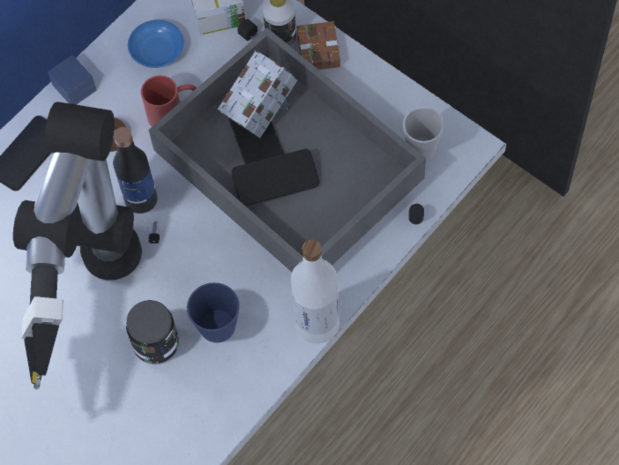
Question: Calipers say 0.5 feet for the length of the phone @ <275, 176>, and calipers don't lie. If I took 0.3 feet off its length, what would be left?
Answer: That would be 0.2 feet.

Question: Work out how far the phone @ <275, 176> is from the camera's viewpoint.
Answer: The camera is 9.2 feet from the phone @ <275, 176>.

